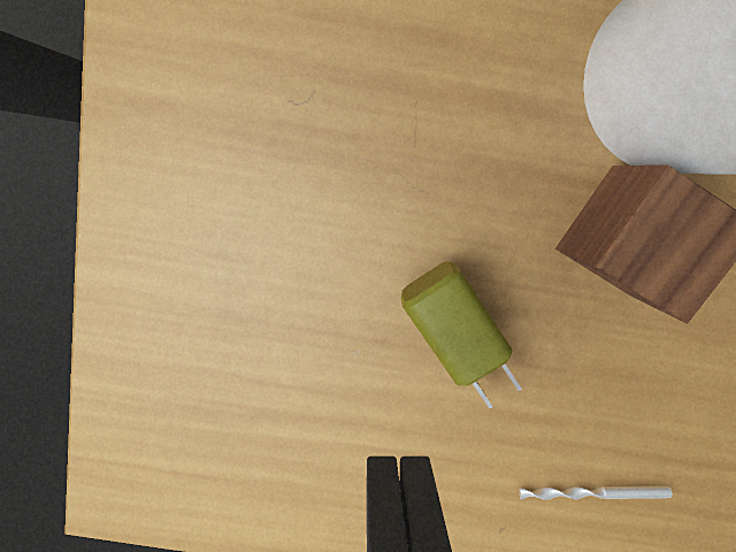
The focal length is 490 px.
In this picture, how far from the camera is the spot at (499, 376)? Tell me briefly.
19.9 cm, roughly.
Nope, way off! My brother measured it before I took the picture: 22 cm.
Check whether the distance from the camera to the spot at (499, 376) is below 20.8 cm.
no
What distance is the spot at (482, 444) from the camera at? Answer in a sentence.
The depth is 22.7 cm.
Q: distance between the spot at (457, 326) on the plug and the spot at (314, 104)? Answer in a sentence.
I get 10.4 cm.
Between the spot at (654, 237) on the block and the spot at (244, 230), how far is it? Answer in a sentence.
It comes to 15.5 cm.
